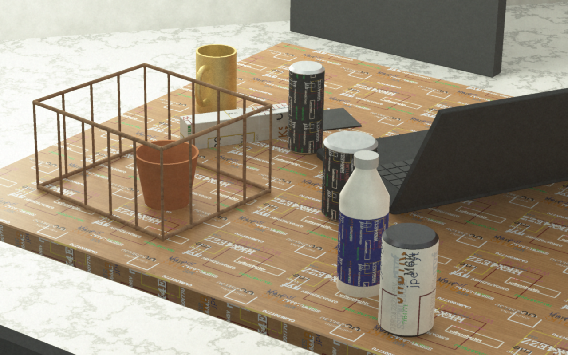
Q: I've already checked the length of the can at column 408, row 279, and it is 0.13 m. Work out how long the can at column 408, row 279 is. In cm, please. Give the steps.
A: Real span = 13.0 cm (from the question)
No estimate is needed, so the answer is 13.0 cm.
